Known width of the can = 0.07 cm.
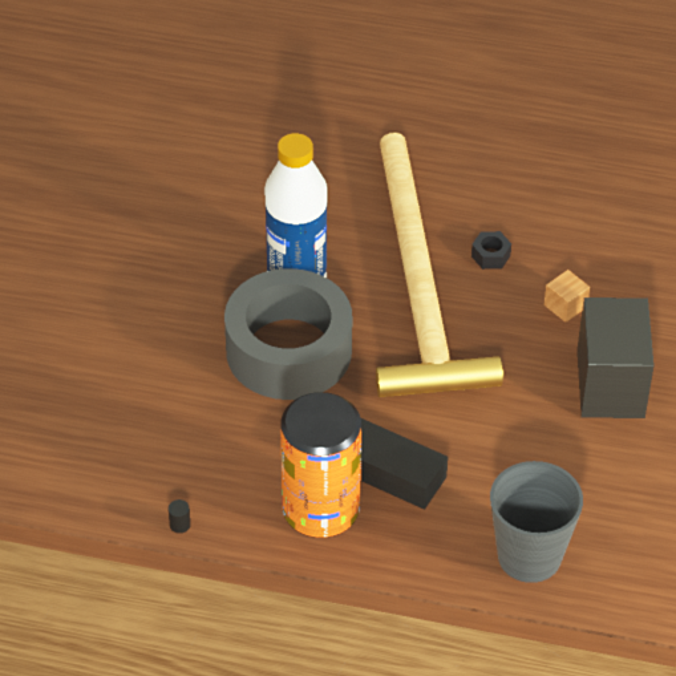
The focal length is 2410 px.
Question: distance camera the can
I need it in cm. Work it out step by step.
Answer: 0.07 cm can't be right, so I'll go by the picture.
Physical size ≈ 6.4 cm
Opposite edges: (282, 464), (360, 464)
Size in pixels = 360 - 282 = 78 px
Distance from the camera = focal length × physical size / size in pixels = 2410 × 6.4 / 78 = 197.7 cm
